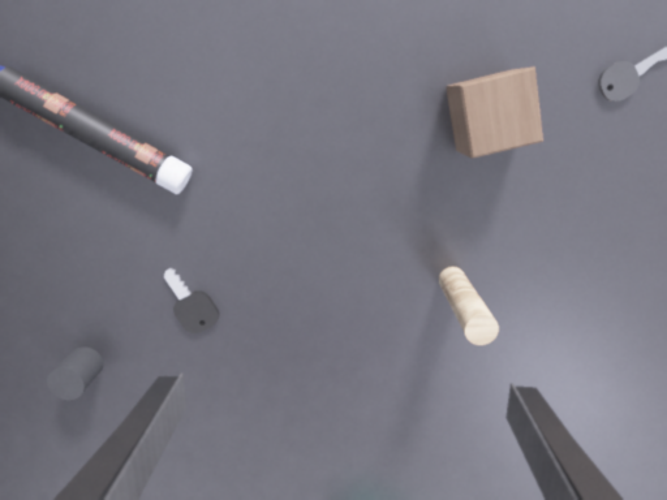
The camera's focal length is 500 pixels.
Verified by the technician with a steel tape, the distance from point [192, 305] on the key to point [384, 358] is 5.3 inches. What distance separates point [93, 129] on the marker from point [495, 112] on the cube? It comes to 8.7 inches.
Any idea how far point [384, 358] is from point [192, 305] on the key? Straight line: 5.3 inches.
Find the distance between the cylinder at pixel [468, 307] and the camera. Depth: 10.4 inches.
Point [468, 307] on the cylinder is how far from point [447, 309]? I get 2.6 inches.
